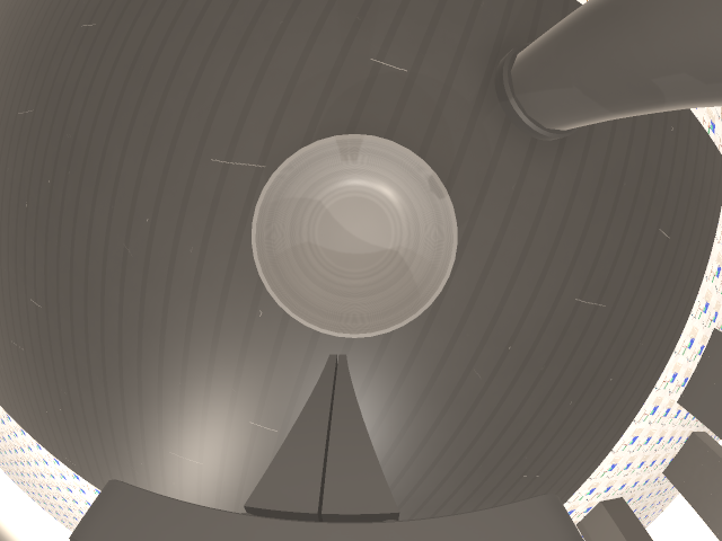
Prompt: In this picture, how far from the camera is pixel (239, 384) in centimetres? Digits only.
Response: 28.2

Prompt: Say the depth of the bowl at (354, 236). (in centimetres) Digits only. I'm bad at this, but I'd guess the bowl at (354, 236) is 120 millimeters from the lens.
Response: 24.5

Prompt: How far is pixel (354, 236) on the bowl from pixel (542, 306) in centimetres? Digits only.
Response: 19

